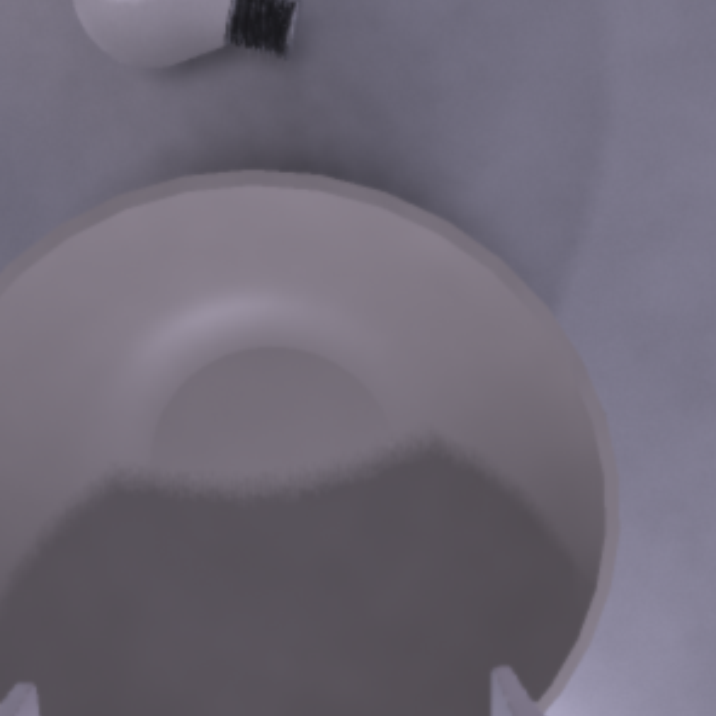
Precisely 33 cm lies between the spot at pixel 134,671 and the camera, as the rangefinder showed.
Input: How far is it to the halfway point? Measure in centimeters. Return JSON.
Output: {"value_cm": 16.5}
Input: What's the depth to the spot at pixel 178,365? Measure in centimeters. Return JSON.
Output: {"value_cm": 33.1}
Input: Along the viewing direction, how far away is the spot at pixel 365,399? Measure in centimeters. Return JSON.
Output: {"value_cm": 33.6}
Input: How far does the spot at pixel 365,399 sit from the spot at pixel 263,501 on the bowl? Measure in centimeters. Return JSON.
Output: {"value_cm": 4.8}
